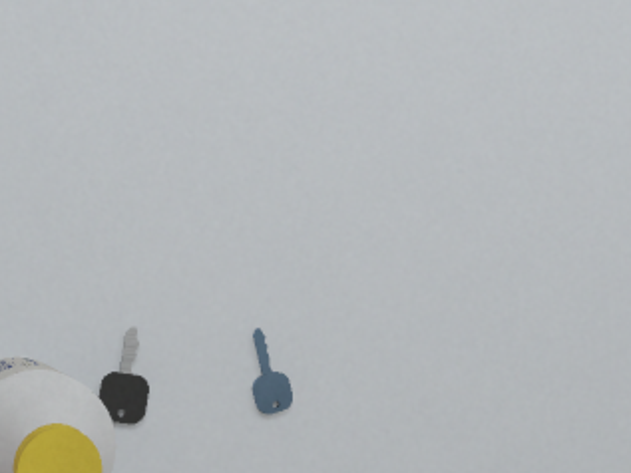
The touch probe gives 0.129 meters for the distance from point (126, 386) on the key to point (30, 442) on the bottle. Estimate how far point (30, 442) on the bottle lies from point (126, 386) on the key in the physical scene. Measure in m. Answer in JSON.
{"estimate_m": 0.129}
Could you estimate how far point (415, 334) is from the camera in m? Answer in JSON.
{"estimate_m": 0.435}
